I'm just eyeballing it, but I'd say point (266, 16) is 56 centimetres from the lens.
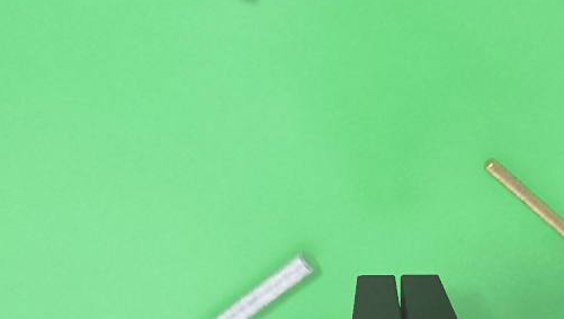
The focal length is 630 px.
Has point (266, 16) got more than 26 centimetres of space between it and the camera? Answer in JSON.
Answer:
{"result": false}
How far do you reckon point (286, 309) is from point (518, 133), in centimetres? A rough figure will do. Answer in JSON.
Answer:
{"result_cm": 7}
